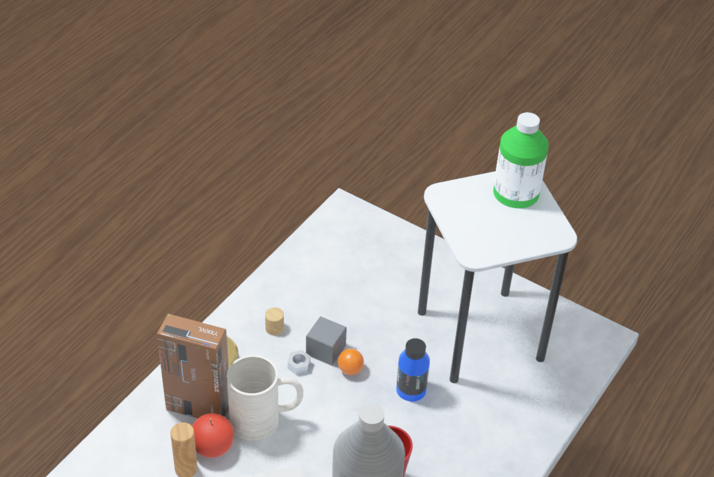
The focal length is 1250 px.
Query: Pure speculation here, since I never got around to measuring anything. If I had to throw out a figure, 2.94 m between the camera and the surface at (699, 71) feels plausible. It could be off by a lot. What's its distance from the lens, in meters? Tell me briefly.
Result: Maybe 3.49 m.
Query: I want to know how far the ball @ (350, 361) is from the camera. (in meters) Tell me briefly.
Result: I'd estimate 1.87 m.
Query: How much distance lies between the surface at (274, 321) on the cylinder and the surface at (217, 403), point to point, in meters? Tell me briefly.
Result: My estimate is 0.19 m.
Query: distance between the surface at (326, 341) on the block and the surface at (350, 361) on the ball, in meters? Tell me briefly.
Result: Just about 0.05 m.
